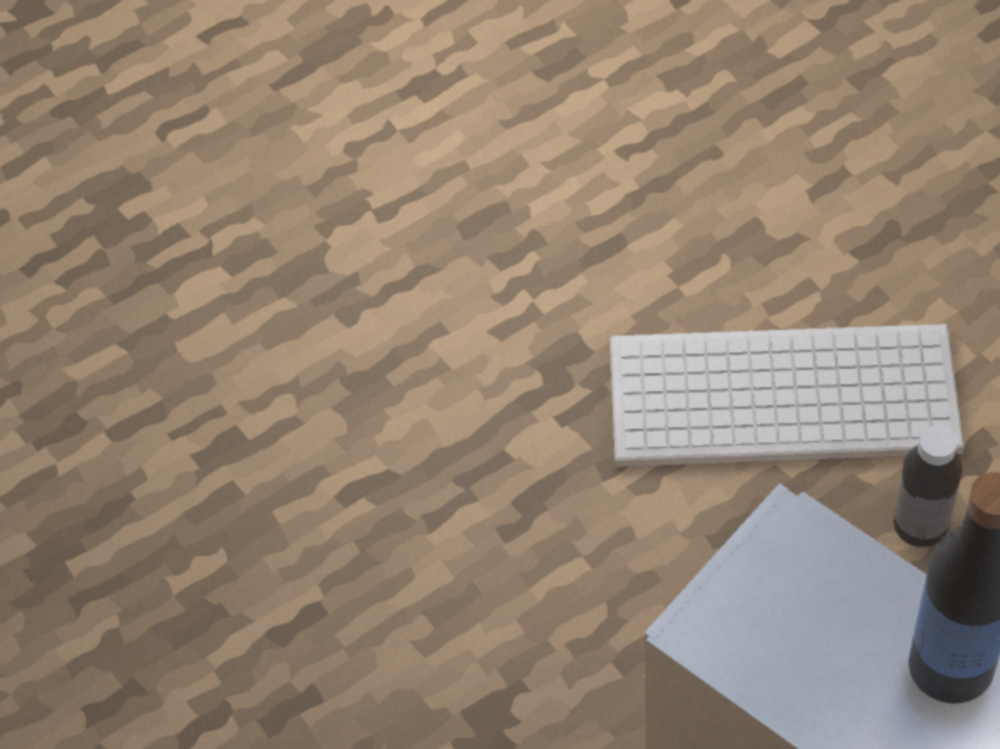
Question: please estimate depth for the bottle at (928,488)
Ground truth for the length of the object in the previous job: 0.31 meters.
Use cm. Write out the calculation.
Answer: Physical size ≈ 4.6 cm
Opposite edges: (901, 479), (956, 492)
Size in pixels = √((956 − 901)² + (492 − 479)²) = 57 px
Focal length ≈ 2210 px
Distance from the camera = focal length × physical size ÷ size in pixels = 2210 × 4.6 ÷ 57 = 178.4 cm
